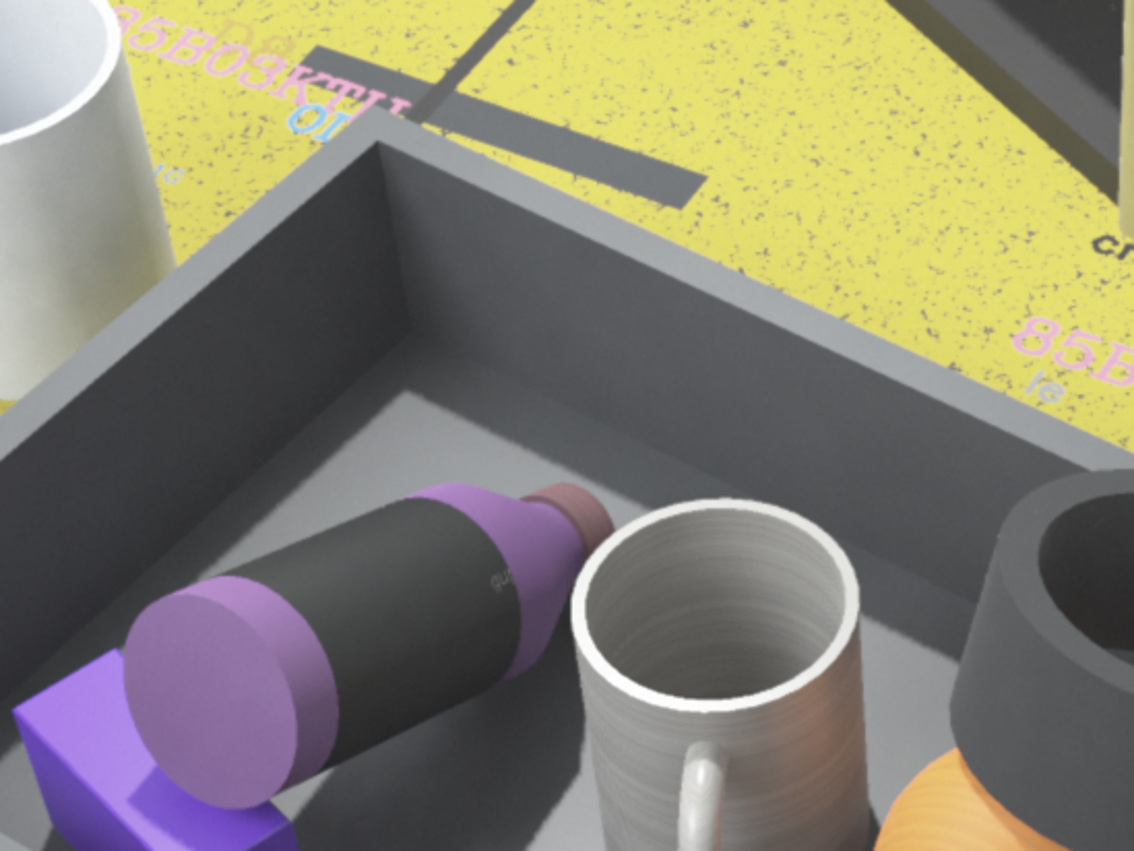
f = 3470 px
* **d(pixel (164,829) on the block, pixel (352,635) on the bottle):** 6.7 cm
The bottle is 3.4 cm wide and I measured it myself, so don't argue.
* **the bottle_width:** 3.4 cm
